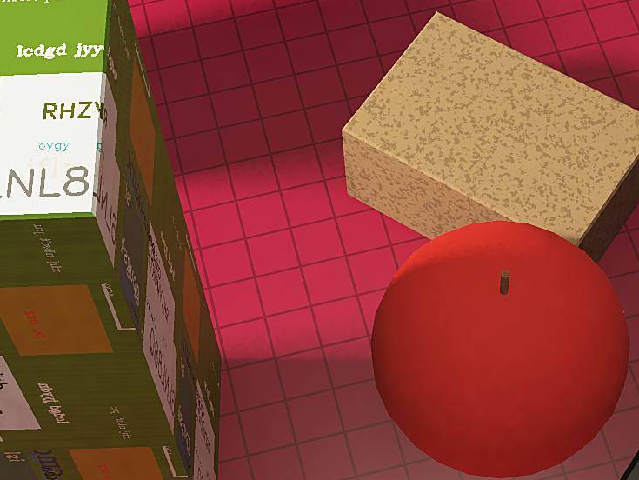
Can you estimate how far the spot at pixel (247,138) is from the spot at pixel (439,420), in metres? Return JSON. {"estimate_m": 0.165}
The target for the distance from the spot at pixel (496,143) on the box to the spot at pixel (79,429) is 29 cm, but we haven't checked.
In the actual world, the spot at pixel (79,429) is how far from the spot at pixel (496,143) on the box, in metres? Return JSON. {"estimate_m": 0.186}
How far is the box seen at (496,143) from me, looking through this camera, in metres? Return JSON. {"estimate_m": 0.531}
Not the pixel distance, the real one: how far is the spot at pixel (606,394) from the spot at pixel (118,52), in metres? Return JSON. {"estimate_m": 0.193}
